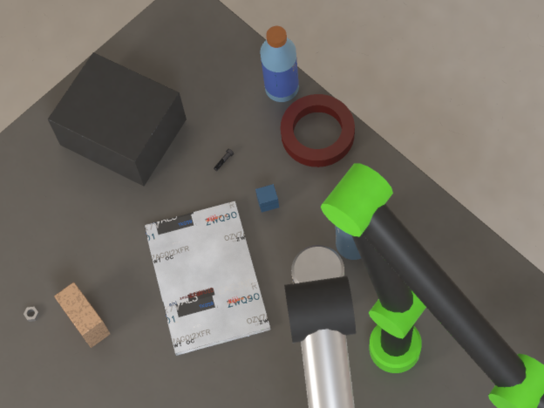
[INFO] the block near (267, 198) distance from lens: 184 centimeters.
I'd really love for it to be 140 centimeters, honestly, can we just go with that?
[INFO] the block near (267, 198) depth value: 184 centimeters.
